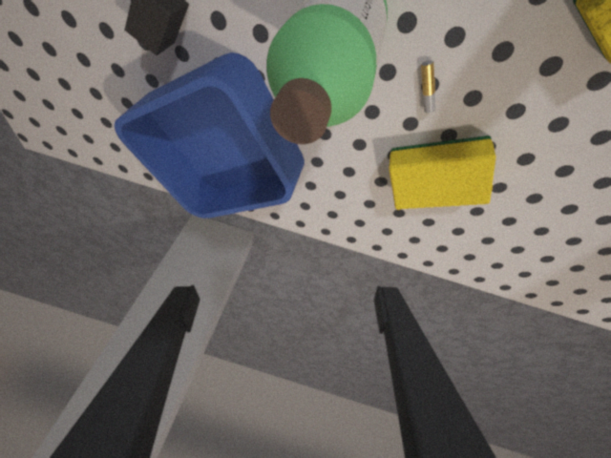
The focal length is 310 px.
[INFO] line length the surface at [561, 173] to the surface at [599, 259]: 15.8 cm.
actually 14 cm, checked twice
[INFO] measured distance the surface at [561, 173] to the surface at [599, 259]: 14 cm.
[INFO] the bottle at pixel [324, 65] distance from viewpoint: 14.2 cm.
